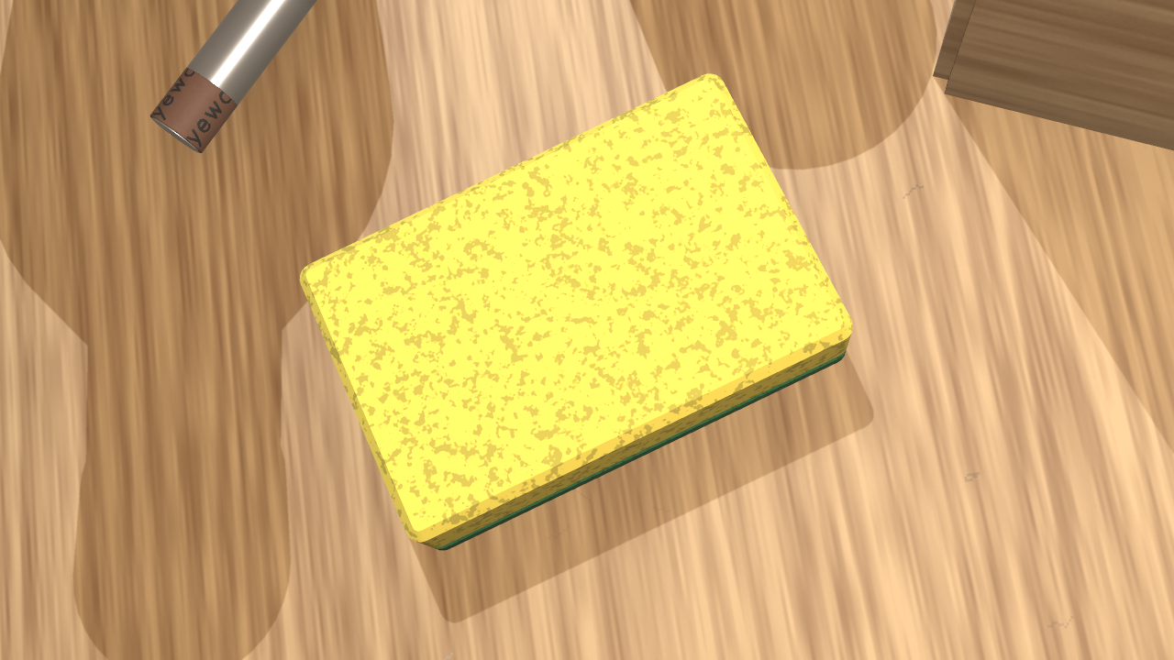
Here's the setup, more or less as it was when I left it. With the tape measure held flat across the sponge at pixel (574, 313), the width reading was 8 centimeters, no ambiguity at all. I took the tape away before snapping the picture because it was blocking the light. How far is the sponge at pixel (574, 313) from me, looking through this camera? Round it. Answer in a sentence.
The sponge at pixel (574, 313) sits 34 centimeters from the camera.

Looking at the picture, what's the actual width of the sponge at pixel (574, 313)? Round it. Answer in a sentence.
In reality, the sponge at pixel (574, 313) is 8 centimeters wide.

